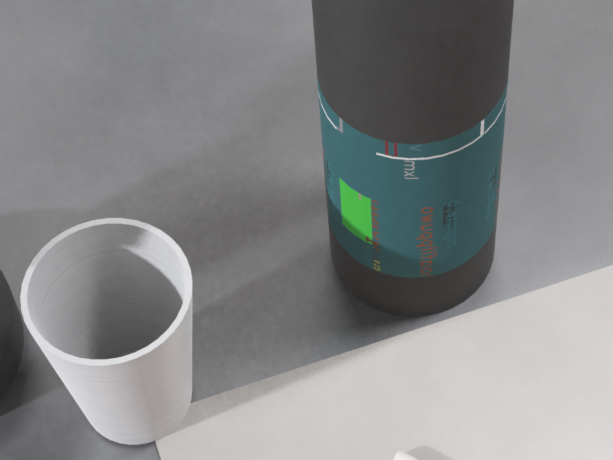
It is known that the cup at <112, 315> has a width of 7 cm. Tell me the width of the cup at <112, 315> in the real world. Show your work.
Real span = 7.0 cm (your figure)
Answer: 7.0 cm
